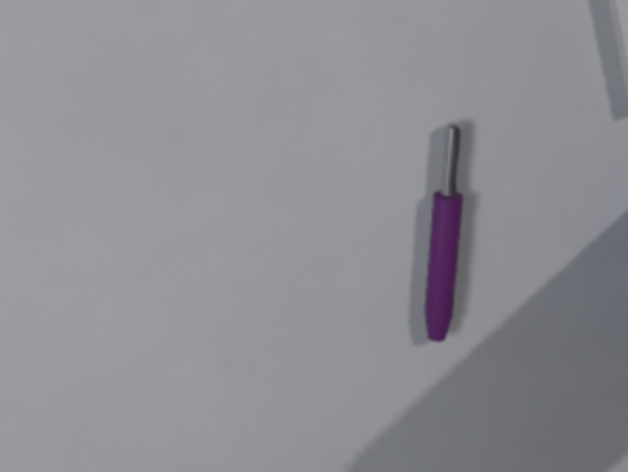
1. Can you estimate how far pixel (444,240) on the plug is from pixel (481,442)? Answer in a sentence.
A straight line from pixel (444,240) on the plug to pixel (481,442) would be 66 mm long.
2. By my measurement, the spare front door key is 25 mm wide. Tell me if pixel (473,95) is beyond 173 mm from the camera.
Yep.
